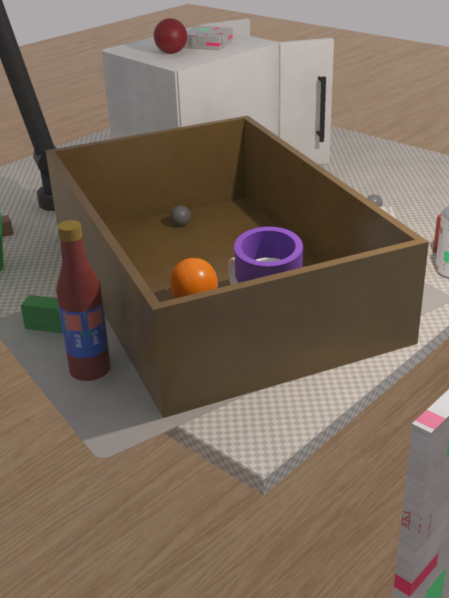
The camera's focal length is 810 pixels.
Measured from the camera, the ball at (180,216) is 153.6 cm away.
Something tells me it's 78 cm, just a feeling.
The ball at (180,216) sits 153.6 cm from the camera.
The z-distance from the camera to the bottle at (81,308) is 109.3 cm.
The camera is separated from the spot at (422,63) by 528.5 cm.
